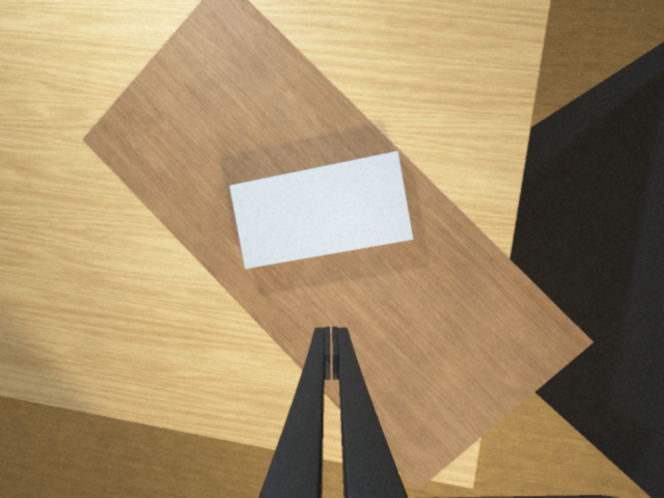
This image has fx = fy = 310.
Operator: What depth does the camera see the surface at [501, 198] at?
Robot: 380 mm, roughly.
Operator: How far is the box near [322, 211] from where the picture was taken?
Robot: 380 mm from the camera.
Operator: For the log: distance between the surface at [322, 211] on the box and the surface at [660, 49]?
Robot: Approximately 649 mm.
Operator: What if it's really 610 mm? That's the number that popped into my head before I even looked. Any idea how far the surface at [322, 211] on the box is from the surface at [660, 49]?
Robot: Just about 649 mm.
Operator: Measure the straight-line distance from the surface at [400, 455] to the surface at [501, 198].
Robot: It's about 354 mm.
